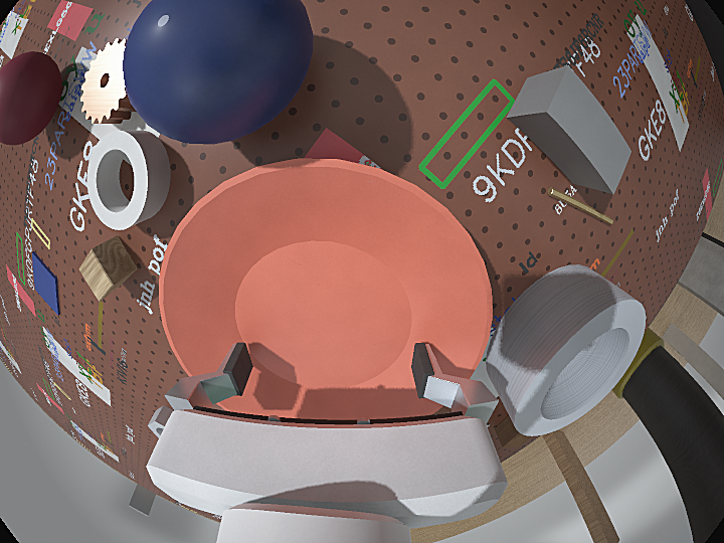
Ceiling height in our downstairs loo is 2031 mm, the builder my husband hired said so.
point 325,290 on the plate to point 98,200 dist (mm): 135
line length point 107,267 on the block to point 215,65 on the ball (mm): 129
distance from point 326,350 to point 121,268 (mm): 132
